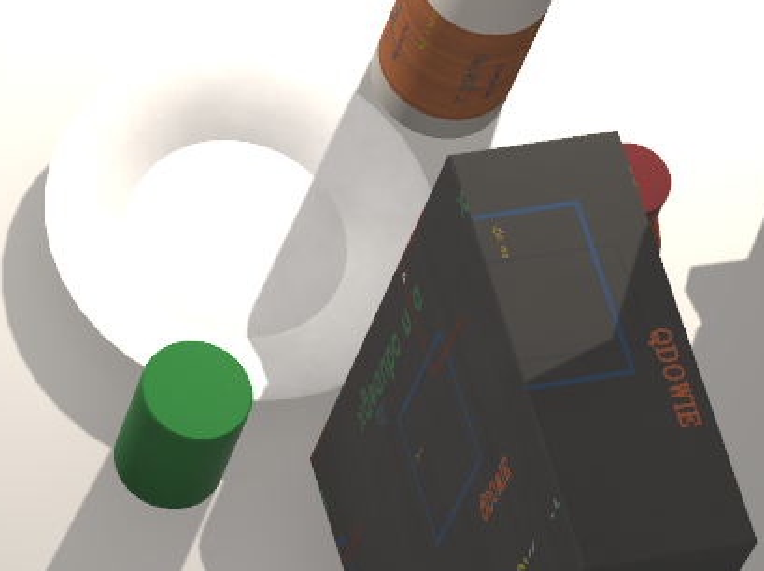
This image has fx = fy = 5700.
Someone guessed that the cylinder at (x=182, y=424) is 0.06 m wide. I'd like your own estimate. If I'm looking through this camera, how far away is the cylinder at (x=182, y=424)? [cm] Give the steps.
Physical size ≈ 4.2 cm
Opposite edges: (131, 403), (234, 447)
Size in pixels = sqrt((234 - 131)^2 + (447 - 403)^2) = 112 px
Depth = focal length * physical size / size in pixels = 5700 * 4.2 / 112 = 213.8 cm
